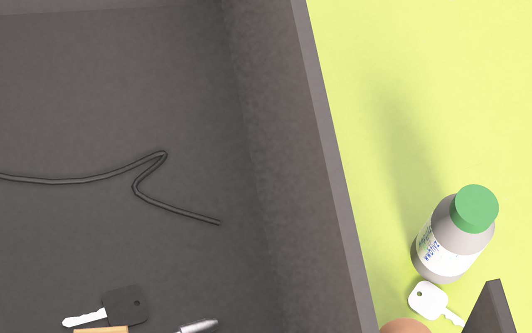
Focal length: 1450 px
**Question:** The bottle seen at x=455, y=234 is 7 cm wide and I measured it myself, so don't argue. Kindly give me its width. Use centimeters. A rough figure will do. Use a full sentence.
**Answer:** In reality, the bottle seen at x=455, y=234 is 7 cm wide.

